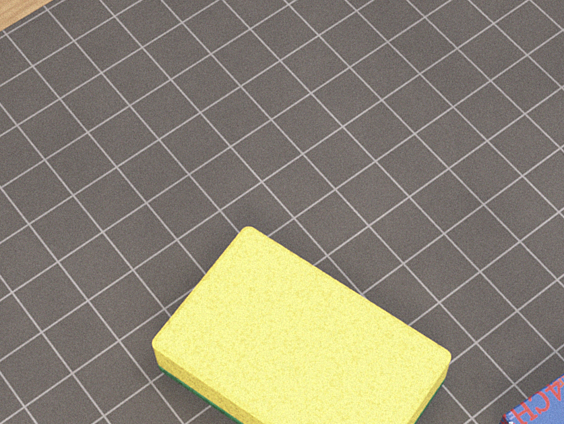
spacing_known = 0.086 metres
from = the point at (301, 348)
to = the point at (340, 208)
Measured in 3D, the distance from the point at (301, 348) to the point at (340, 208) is 0.086 metres.
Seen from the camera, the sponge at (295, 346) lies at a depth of 0.506 metres.
